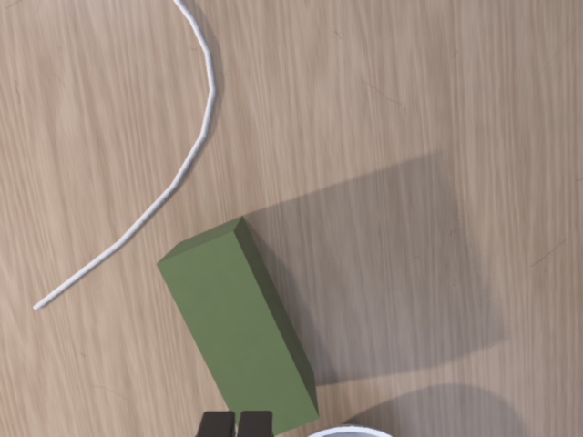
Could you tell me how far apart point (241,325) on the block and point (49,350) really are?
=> Approx. 13.7 centimetres.
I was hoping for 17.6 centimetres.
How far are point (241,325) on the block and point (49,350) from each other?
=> Approx. 13.7 centimetres.
